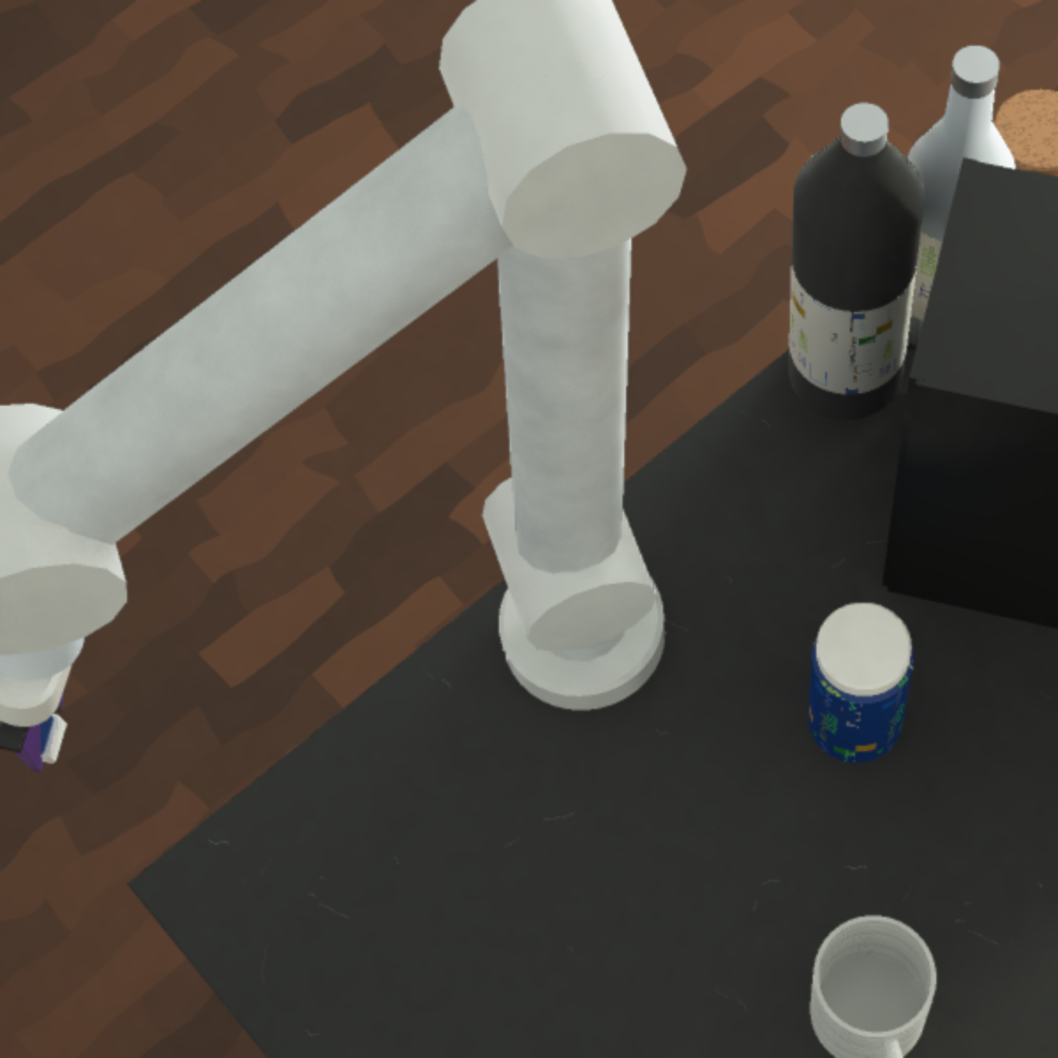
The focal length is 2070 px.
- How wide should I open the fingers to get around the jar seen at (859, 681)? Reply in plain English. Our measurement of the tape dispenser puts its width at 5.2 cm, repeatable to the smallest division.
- Around 6 cm across.
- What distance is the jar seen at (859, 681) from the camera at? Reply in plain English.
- Roughly 133 cm.
